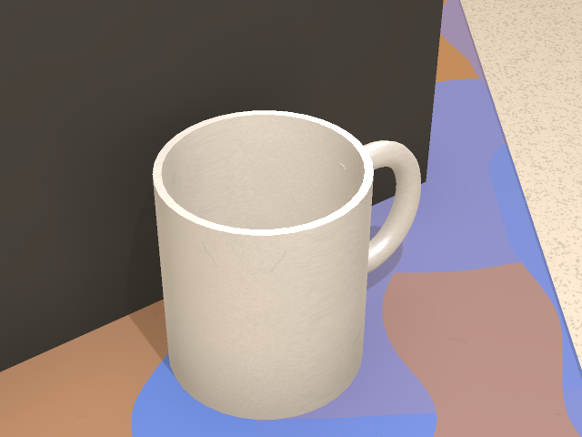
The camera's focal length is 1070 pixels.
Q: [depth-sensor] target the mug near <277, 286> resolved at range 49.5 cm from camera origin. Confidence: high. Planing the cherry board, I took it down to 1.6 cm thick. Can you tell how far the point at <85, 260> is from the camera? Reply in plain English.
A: That's 57.1 cm.
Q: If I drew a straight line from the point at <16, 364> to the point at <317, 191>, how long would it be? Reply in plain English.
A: It comes to 18.8 cm.
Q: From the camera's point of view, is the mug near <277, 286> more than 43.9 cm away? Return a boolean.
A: true
